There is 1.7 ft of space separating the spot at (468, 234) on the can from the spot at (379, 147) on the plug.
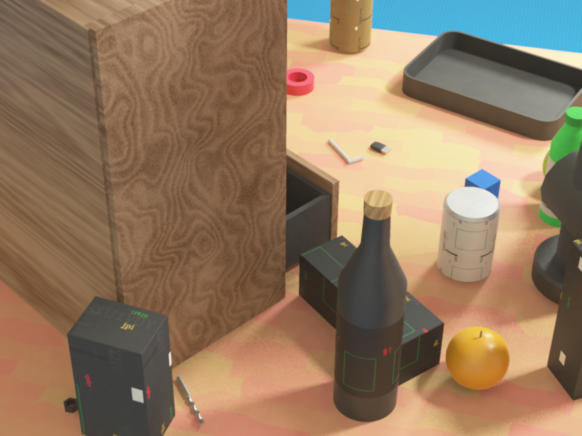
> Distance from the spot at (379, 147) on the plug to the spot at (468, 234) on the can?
1.7 ft
